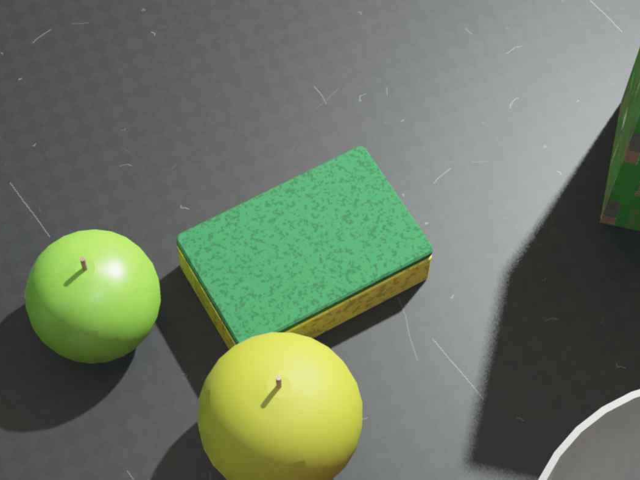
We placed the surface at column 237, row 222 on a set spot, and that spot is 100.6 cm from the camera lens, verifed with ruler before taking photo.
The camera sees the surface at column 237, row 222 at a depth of 100.6 cm.
